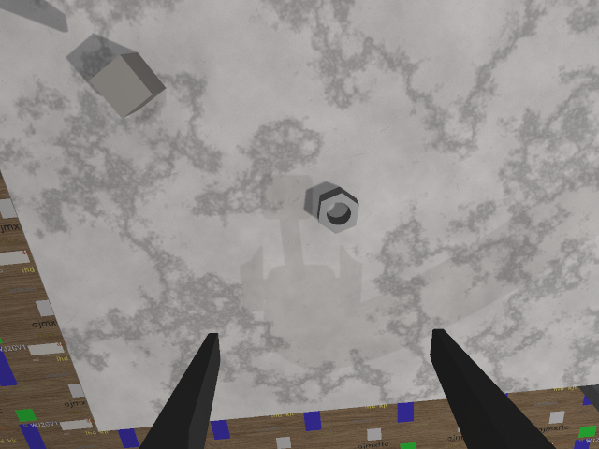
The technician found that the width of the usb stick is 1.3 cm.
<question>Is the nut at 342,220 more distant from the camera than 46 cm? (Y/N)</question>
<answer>N.</answer>
